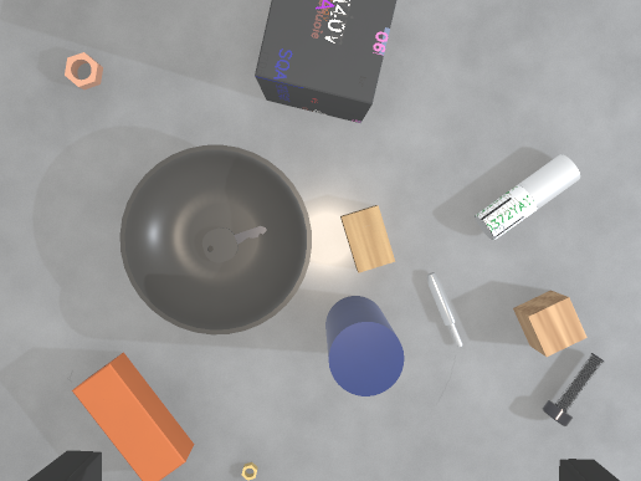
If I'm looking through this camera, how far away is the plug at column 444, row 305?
The plug at column 444, row 305 sits about 0.388 m away.
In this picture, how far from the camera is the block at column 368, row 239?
Maybe 0.374 m.
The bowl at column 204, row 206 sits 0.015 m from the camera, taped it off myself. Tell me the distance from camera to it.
I think there's been a mix-up: it looks like 0.386 m, not 0.015 m.
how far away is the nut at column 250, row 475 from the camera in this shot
Maybe 0.401 m.
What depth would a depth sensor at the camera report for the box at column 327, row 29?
Its depth is about 0.305 m.
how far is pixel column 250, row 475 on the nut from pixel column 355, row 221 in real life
It comes to 0.189 m.
